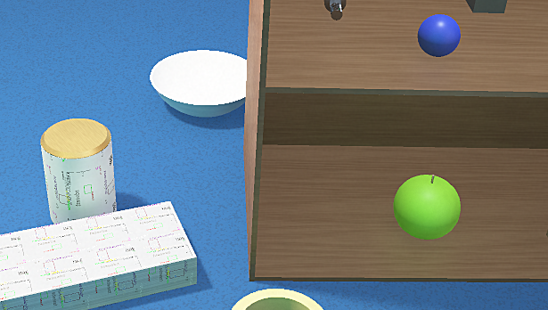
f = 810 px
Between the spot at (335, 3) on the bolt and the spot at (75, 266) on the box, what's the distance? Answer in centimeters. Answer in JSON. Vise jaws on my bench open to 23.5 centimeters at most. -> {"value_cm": 37.2}
